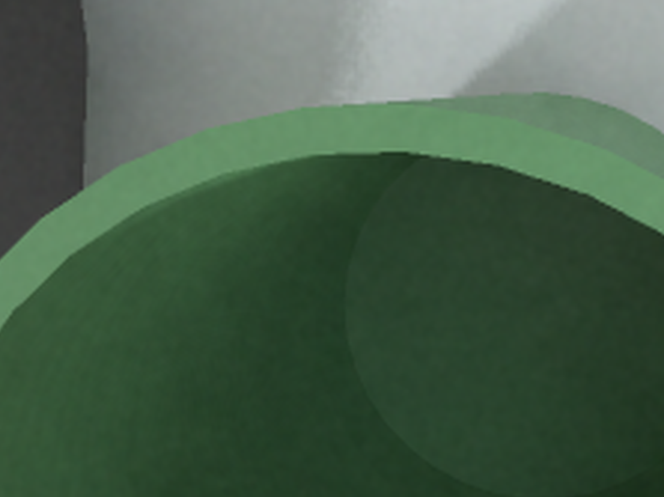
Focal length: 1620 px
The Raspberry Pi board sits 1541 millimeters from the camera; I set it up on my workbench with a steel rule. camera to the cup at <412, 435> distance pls around 194 millimeters
